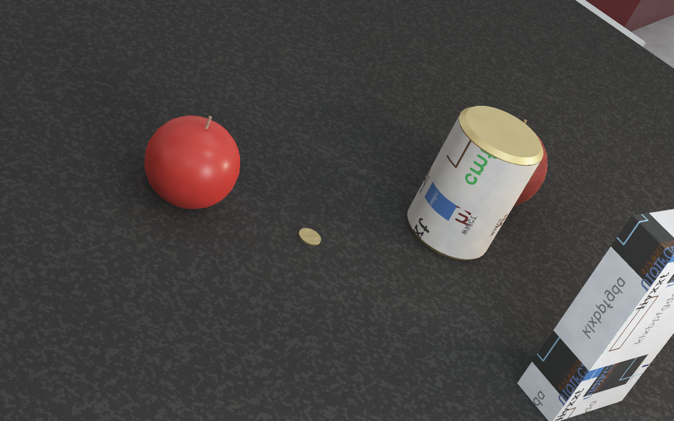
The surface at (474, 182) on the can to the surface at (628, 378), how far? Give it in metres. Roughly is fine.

About 0.19 meters.

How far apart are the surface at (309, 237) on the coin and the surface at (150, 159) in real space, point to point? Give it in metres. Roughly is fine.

About 0.14 meters.

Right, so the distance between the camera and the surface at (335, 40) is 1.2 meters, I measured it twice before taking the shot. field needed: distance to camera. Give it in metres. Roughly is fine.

1.2 meters.

